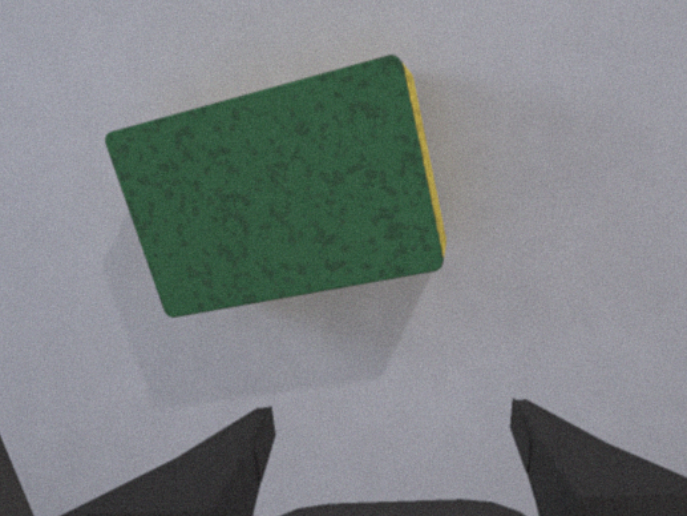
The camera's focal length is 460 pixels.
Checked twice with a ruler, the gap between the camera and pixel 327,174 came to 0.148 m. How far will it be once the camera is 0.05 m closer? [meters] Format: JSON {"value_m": 0.098}
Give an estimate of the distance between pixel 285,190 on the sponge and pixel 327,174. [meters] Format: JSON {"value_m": 0.015}
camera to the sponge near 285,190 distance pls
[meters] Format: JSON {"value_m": 0.153}
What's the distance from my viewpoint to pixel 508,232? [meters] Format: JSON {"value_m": 0.17}
